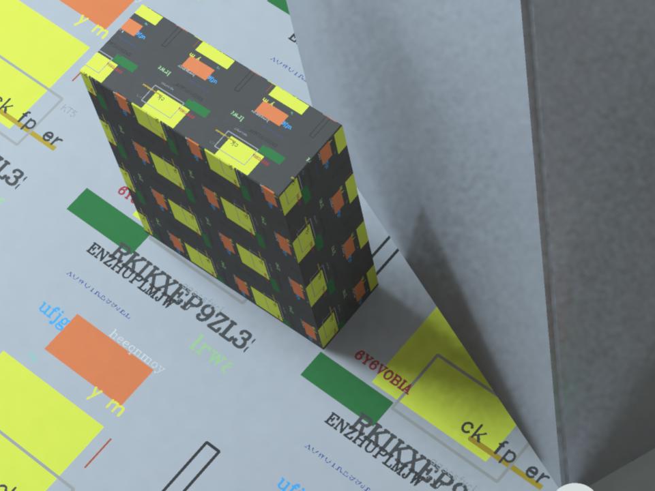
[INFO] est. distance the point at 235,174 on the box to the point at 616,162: 33.1 cm
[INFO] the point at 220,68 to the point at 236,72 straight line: 1.2 cm
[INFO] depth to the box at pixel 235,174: 136.8 cm
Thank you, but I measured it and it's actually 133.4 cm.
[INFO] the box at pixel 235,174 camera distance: 133.4 cm
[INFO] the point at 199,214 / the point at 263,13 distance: 26 cm
